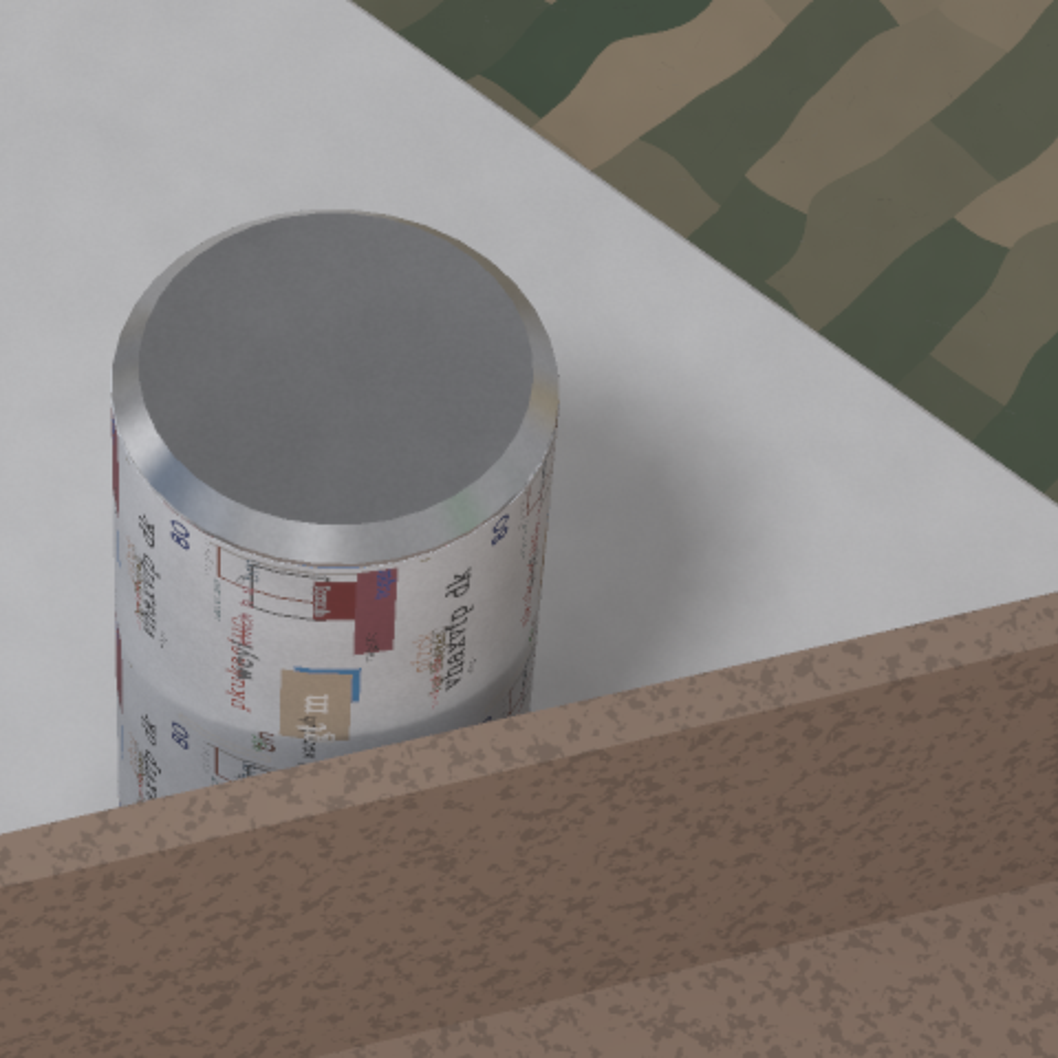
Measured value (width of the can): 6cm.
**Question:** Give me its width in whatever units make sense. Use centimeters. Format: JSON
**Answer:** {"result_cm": 6}

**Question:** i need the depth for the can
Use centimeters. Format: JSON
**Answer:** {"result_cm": 69.6}

